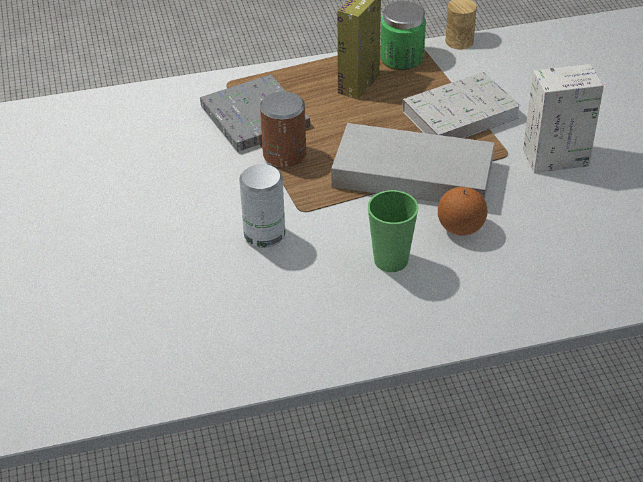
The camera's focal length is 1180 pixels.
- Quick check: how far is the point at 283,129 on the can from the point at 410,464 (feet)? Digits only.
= 2.5
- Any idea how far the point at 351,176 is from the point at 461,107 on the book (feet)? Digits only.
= 0.9
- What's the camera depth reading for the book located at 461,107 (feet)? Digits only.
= 6.8
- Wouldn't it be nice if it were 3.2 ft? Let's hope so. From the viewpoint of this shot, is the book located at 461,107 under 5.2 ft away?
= nope
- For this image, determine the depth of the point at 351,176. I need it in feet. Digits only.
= 6.3
